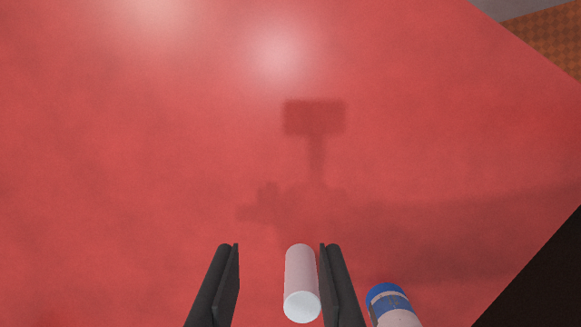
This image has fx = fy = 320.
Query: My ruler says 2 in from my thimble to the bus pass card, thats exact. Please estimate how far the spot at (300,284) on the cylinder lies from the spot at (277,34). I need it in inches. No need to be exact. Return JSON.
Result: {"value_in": 9}
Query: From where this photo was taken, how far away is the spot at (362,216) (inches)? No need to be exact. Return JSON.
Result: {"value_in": 13}
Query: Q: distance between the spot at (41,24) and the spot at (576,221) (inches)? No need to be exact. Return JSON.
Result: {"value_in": 35}
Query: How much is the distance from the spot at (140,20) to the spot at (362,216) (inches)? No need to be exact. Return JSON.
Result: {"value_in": 11}
